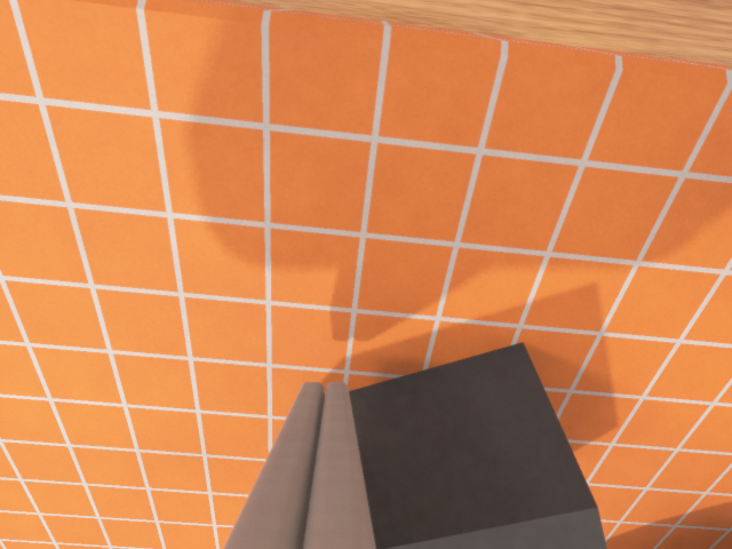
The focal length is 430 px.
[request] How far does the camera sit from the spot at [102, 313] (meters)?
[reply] 0.103
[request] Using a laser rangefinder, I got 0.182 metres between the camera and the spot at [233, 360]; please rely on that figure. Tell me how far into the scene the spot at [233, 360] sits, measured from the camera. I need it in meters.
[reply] 0.182
